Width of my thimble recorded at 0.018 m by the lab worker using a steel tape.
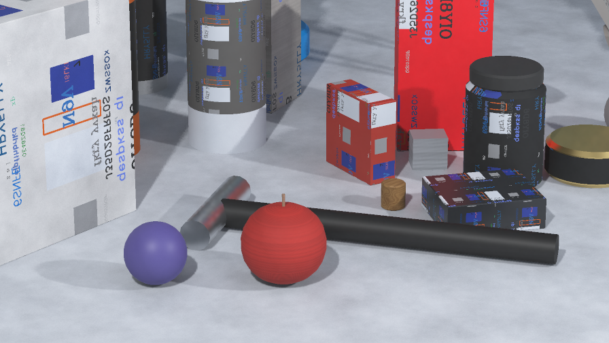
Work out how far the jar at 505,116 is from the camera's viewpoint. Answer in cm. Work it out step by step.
Real span ≈ 7.1 cm
Edge pixels: (465, 118), (544, 122)
Span in the image = √((544 − 465)² + (122 − 118)²) = 79 px
Focal length ≈ 1760 px
Distance = focal length × real span / span in the image = 1760 × 7.1 / 79 = 158.2 cm
